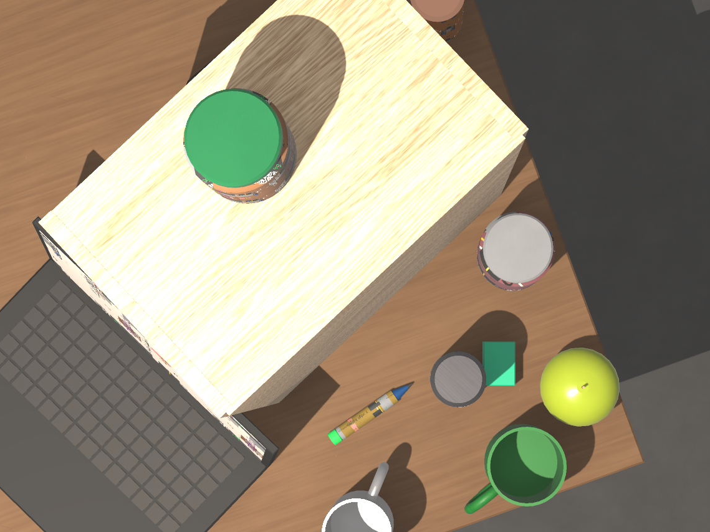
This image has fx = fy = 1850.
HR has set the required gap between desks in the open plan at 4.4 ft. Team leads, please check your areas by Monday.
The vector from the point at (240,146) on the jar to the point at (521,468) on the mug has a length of 2 ft.
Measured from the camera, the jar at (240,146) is 4 ft away.
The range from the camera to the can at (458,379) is 6 ft.
